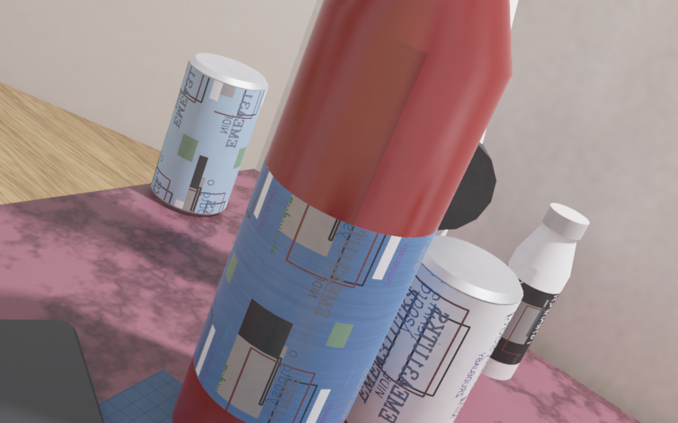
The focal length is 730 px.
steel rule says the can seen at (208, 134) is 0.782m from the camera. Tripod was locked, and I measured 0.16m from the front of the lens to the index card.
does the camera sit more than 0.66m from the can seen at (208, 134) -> Yes.
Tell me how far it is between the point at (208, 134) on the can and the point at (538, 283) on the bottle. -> Around 0.373m.
